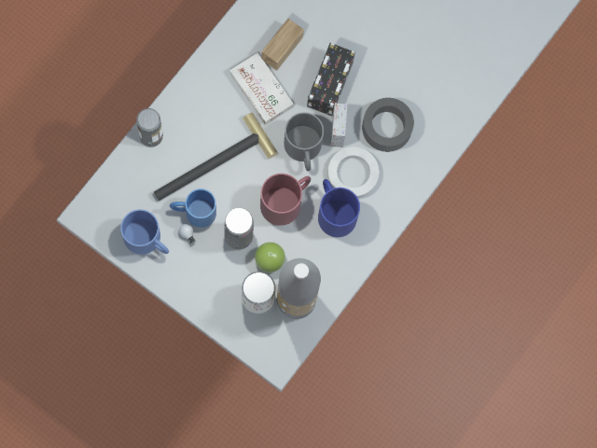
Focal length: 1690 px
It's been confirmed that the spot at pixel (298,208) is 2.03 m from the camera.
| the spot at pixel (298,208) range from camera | 2.03 m |
